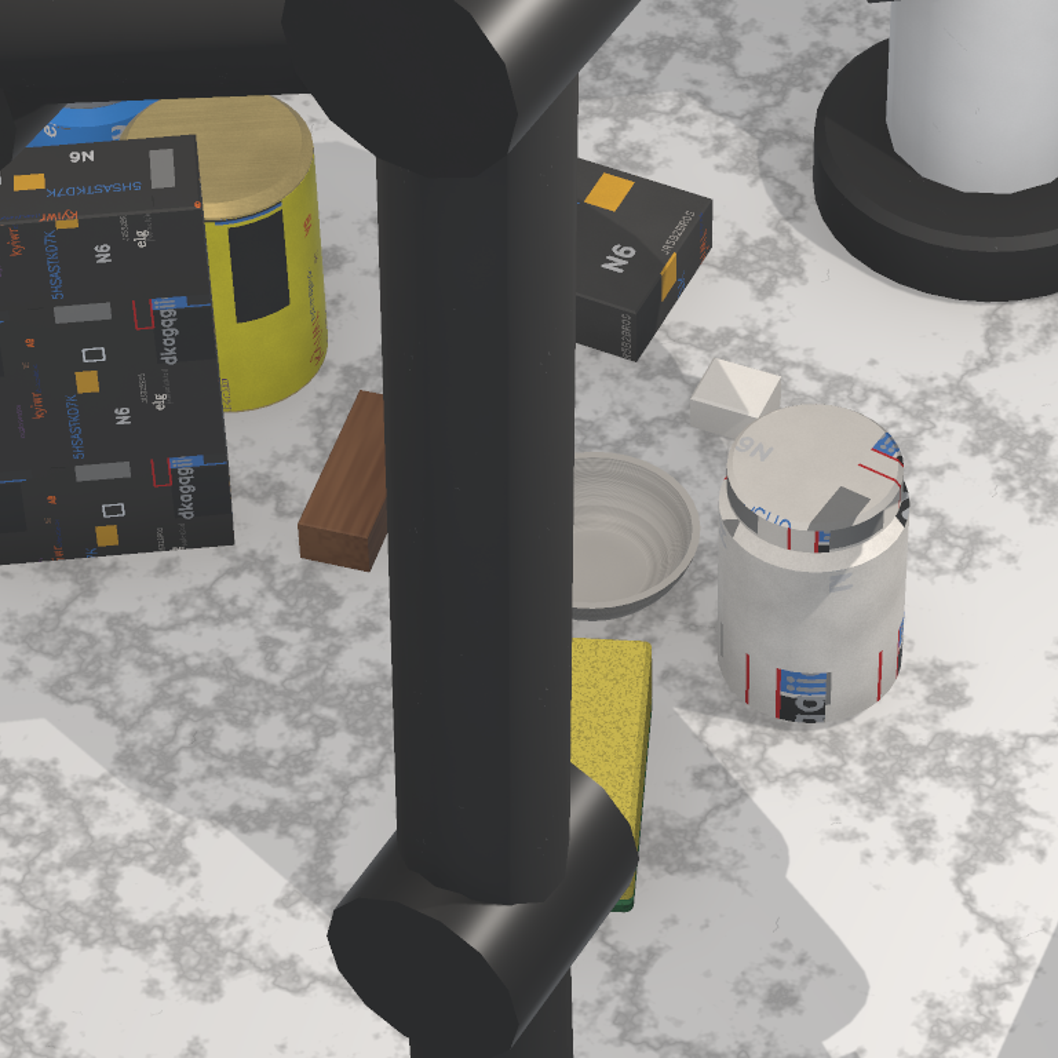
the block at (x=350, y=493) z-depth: 1.8 meters
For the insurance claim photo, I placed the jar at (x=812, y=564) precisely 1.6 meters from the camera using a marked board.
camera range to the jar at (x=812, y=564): 1.6 meters
